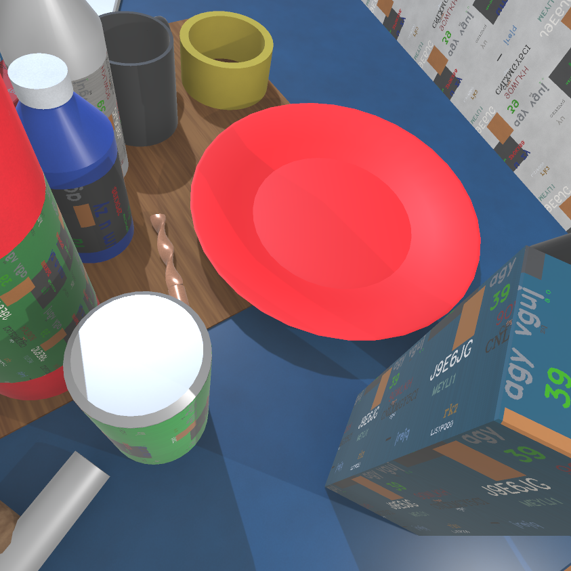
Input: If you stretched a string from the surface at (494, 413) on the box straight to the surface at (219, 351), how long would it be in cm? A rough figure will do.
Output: about 23 centimeters
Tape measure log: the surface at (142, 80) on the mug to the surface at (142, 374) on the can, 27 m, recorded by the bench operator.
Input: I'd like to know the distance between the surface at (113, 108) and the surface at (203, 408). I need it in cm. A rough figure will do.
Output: about 24 centimeters
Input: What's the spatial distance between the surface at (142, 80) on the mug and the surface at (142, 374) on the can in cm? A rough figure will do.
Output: That 27 m doesn't fit this picture. I'd estimate 27 centimeters.
